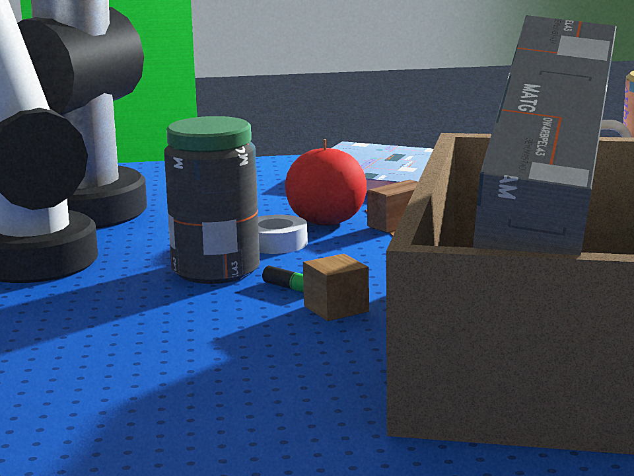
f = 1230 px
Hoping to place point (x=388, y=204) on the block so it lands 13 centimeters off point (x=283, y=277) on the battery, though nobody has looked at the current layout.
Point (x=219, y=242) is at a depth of 100.4 centimeters.
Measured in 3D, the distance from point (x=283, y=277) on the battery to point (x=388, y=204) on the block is 17.1 centimeters.
